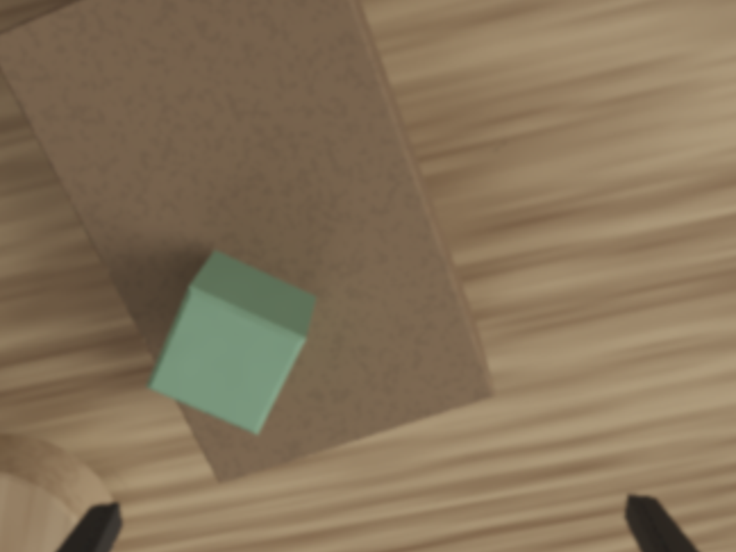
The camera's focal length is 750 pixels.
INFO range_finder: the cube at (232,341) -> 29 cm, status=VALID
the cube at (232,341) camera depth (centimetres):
29
